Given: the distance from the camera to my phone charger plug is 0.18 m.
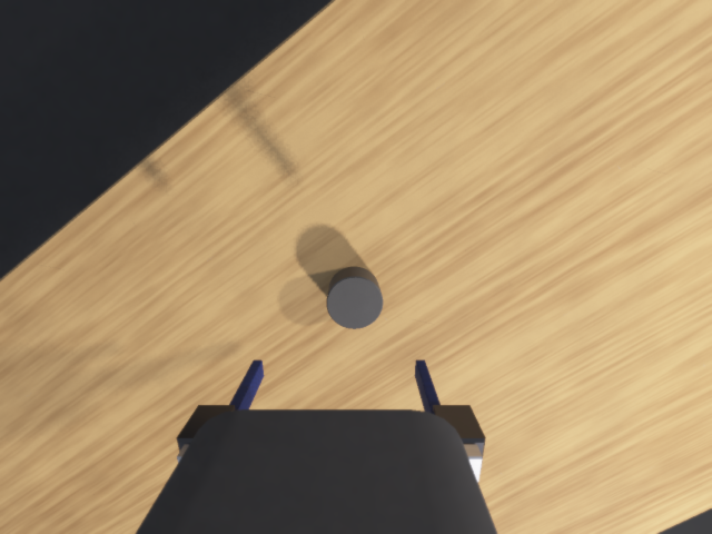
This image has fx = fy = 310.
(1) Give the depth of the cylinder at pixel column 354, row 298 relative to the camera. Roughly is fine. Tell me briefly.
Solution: Depth: 0.21 m.
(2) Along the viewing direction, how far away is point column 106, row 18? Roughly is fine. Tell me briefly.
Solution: 0.81 m, roughly.
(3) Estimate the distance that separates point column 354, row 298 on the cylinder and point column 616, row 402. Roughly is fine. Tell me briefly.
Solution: 0.26 m or so.
